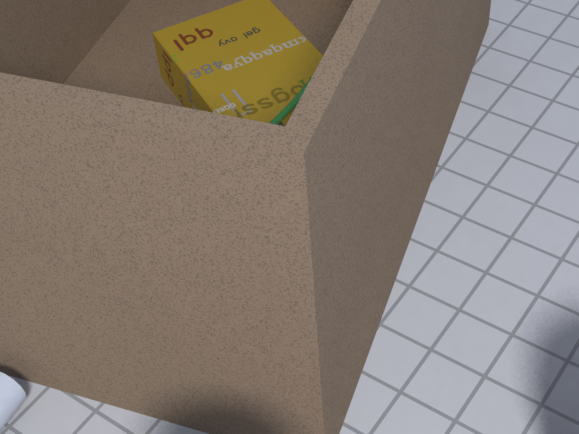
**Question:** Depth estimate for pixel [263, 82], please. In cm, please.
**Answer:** 64.7 centimeters

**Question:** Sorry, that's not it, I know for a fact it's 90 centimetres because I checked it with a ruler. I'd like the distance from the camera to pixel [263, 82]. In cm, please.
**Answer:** 90 centimeters

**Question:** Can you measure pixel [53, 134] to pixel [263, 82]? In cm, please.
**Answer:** 39.6 centimeters

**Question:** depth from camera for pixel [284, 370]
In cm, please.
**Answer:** 61.5 centimeters

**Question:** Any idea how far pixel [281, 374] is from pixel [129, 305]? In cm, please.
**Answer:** 10.8 centimeters

